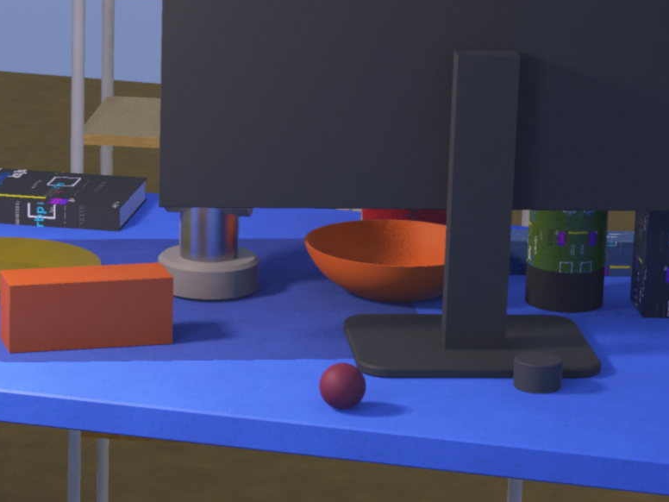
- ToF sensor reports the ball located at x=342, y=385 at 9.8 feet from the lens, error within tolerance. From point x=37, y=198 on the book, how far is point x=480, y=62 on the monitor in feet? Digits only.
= 3
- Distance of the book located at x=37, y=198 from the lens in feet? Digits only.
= 12.4
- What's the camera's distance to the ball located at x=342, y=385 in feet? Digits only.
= 9.8
